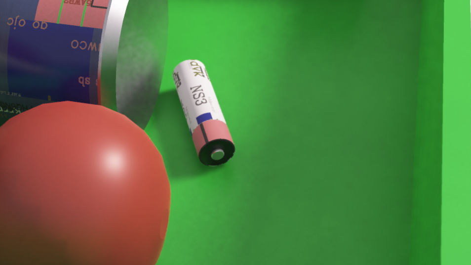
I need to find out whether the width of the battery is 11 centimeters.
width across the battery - 1.4 centimeters
